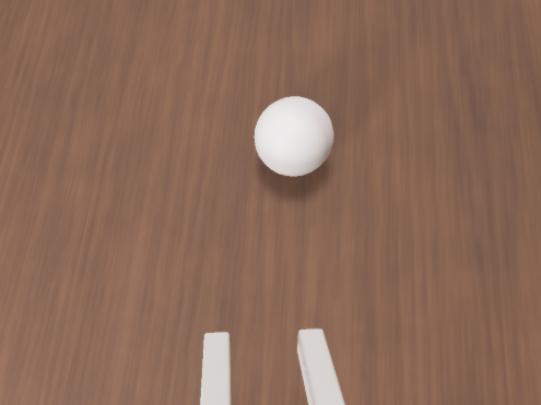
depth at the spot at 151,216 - 22.8cm
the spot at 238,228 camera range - 22.7cm
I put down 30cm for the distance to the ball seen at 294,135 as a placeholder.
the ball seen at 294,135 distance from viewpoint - 20.1cm
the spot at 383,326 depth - 21.3cm
